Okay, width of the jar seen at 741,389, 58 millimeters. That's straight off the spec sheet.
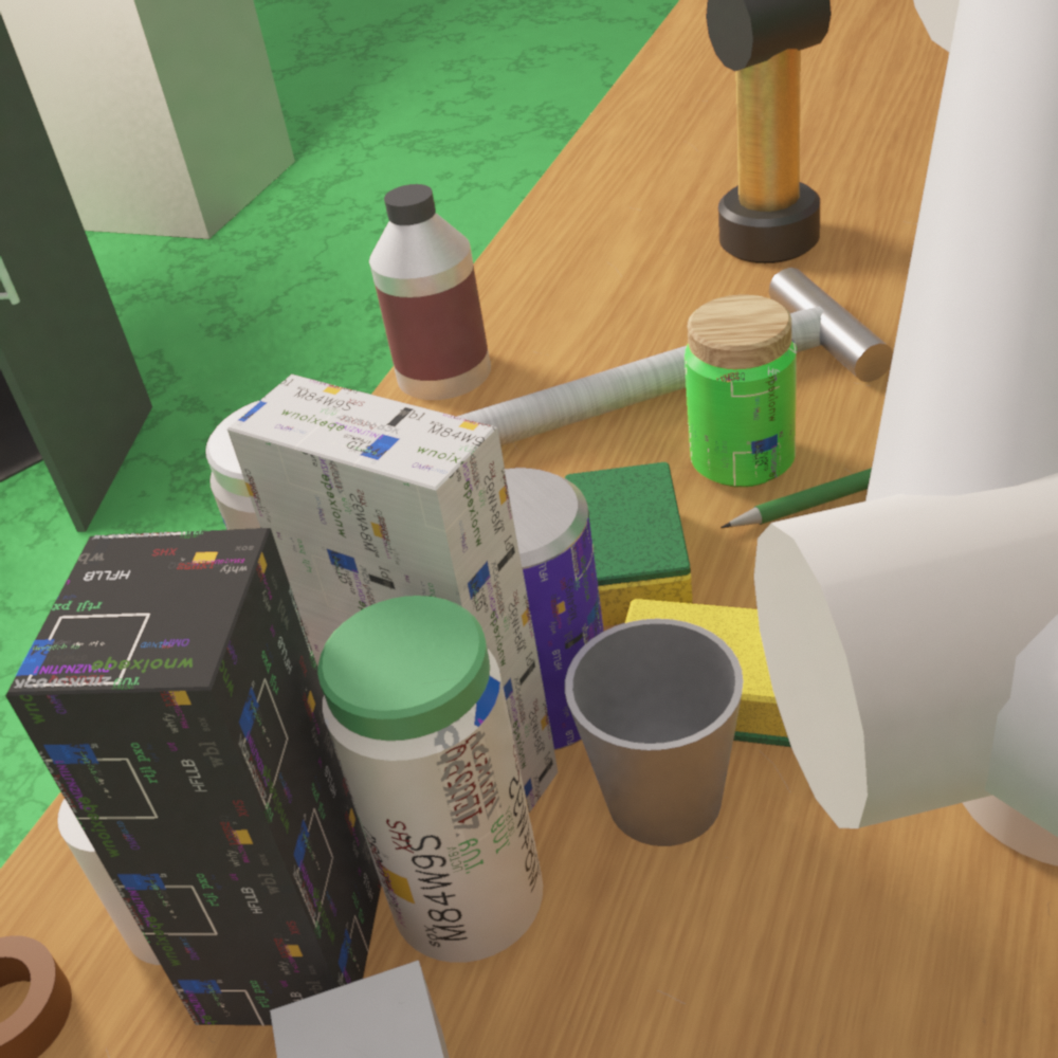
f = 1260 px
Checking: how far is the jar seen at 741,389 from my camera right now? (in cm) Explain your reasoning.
Physical span = 5.8 cm, as given
Edges: (687, 391), (795, 391)
Span in the image = 795 - 687 = 108 px
Distance from the camera = focal length × physical span / span in the image = 1260 × 5.8 / 108 = 67.7 cm
